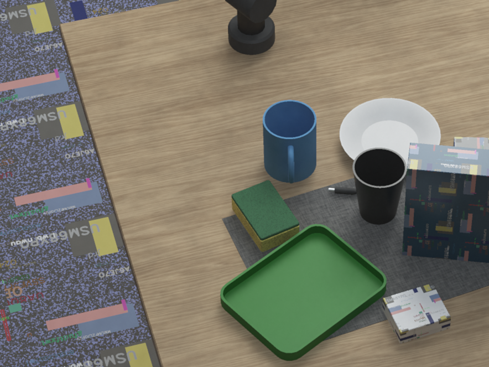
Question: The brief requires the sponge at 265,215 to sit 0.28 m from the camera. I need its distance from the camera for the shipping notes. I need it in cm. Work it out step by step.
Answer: Actual size: about 7.6 cm
Edges: (245, 227), (283, 201)
Apparent size = sqrt((283 - 245)^2 + (227 - 201)^2) = 46 px
Focal length: about 1850 px
Depth = focal length * actual size / apparent size = 1850 * 7.6 / 46 = 305.7 cm
